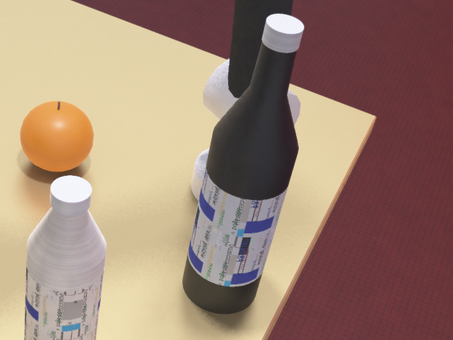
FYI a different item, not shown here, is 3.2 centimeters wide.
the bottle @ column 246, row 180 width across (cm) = 7.4
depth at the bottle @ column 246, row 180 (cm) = 68.9
